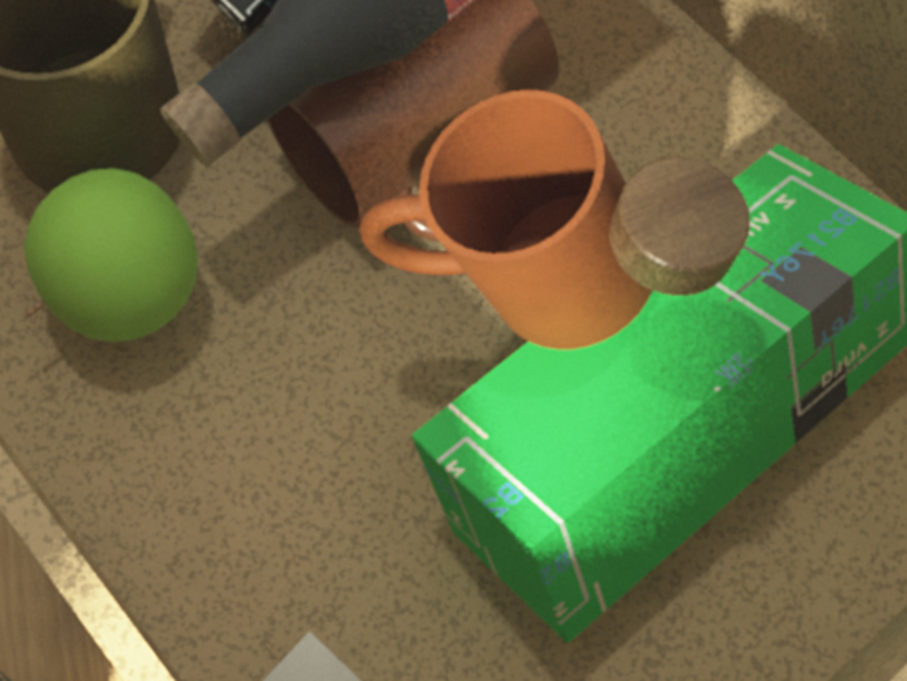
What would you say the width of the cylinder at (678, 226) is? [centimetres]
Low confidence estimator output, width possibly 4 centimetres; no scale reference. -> 4.3 centimetres
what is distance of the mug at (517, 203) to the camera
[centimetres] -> 59 centimetres
